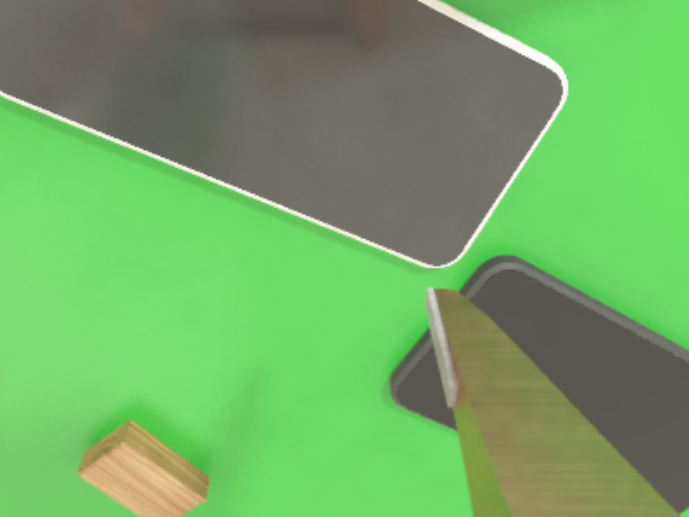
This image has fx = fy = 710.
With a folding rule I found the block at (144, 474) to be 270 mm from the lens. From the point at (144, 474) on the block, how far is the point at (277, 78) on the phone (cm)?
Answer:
16.1
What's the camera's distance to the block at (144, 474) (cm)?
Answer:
27
